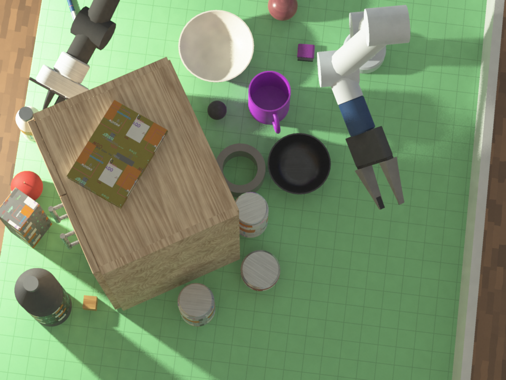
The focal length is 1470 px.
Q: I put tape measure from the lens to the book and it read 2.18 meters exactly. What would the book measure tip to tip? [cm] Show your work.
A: Depth = 218.0 cm (your figure)
Opposite edges: (93, 192), (141, 115)
Size in pixels = √((141 - 93)² + (192 - 115)²) = 91 px
Physical size = depth × size in pixels / focal length = 218.0 × 91 / 1470 = 13.5 cm
